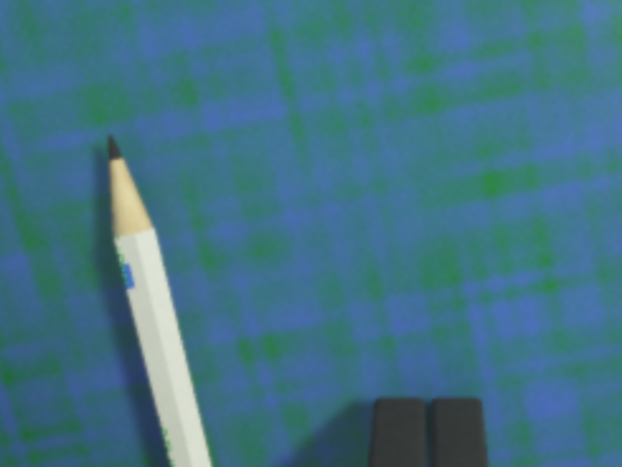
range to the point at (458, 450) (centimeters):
10.9
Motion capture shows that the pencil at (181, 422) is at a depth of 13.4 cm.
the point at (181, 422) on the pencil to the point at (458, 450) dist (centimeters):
5.7
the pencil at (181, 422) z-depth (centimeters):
13.4
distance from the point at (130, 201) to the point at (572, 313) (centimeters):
9.1
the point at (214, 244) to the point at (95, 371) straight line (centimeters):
3.9
